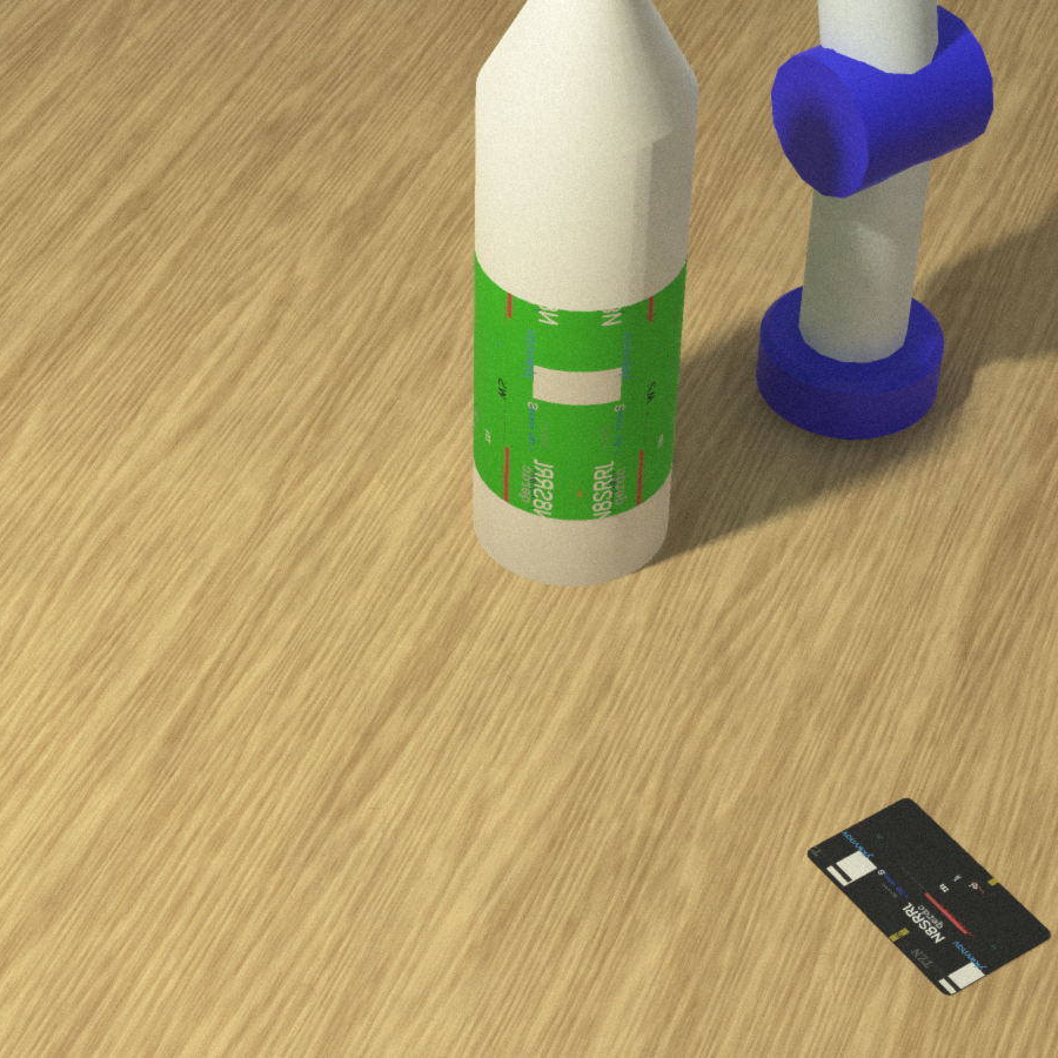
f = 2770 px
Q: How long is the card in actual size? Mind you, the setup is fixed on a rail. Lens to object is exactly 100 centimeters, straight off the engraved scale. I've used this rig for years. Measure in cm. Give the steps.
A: Distance = 100.0 cm (as stated)
Endpoints: (857, 823), (1001, 966)
Span in pixels = √((1001 - 857)² + (966 - 823)²) = 203 px
Actual span = distance · span in pixels / focal length = 100.0 · 203 / 2770 = 7.3 cm
